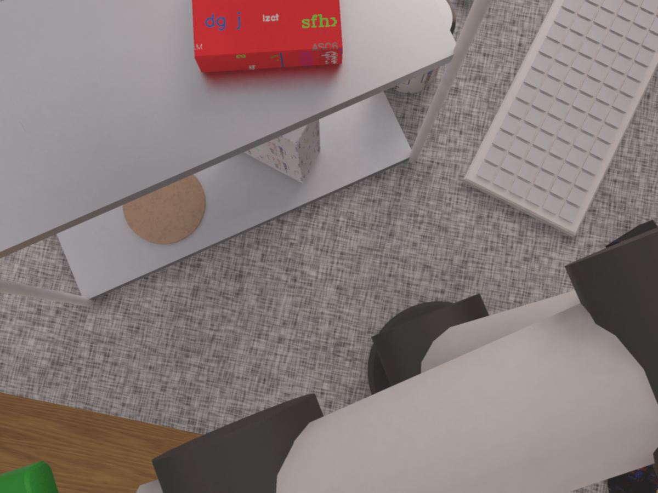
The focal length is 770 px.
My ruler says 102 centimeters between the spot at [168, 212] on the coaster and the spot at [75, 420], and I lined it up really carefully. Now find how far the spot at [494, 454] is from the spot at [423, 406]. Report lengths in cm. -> 5.4 centimeters.
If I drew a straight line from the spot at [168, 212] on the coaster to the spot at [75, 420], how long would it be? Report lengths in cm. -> 102 centimeters.
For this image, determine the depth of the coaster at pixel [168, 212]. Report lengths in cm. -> 99.3 centimeters.
